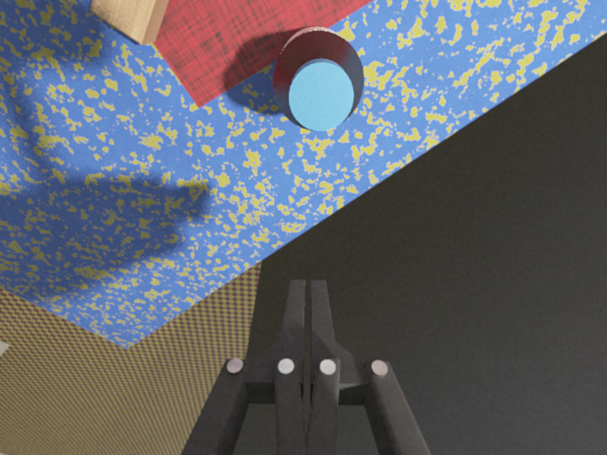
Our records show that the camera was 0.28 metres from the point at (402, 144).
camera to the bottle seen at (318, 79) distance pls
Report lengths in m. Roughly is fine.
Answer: 0.15 metres from the camera.
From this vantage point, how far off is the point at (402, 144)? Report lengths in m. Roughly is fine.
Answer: The camera is 0.28 metres from the point at (402, 144).
